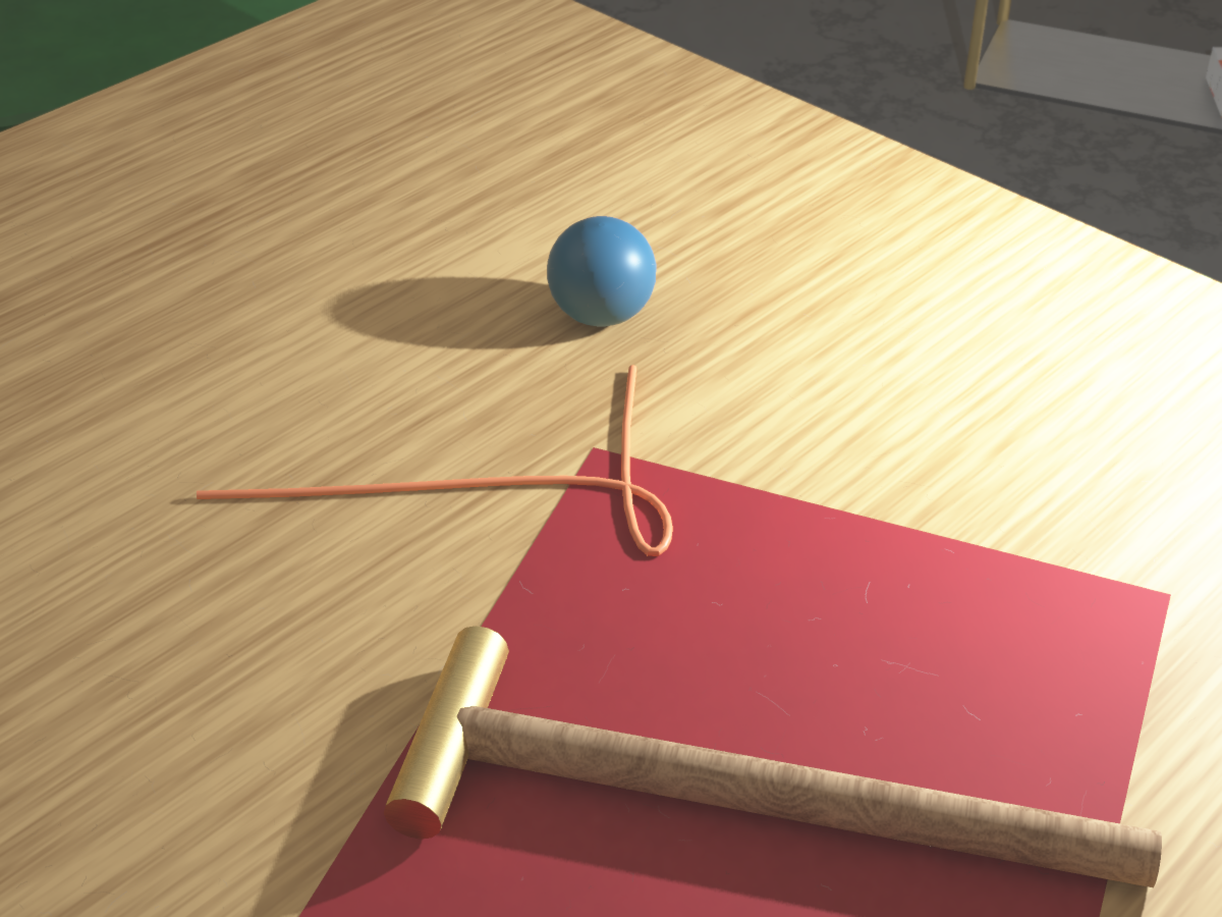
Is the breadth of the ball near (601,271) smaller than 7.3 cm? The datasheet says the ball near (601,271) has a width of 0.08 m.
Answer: no
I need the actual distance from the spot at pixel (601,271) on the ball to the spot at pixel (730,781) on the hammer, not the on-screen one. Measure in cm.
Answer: approximately 45.7 cm
